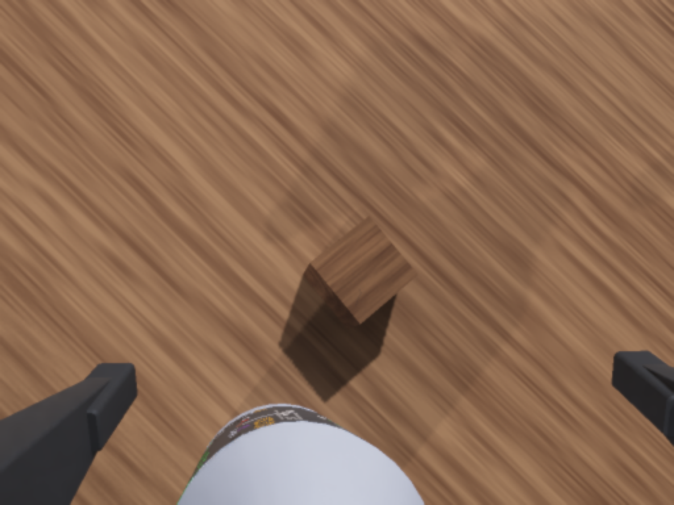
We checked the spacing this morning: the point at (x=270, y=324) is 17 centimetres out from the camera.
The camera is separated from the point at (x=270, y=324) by 17 centimetres.
